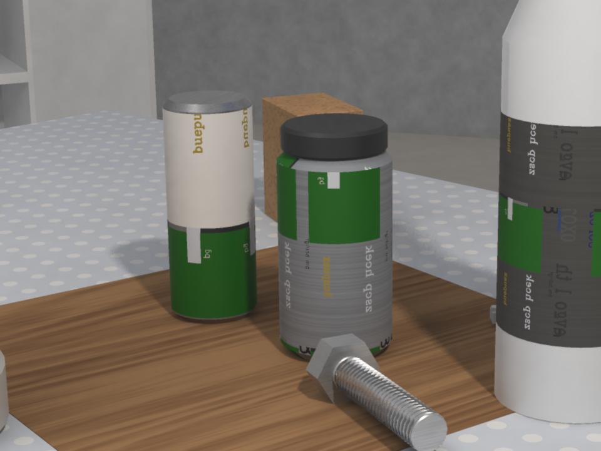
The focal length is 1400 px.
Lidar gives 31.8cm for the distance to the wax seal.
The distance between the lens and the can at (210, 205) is 81.9cm.
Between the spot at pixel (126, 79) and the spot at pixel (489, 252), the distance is 134.9cm.
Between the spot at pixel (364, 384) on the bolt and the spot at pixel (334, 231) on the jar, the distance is 9.6cm.
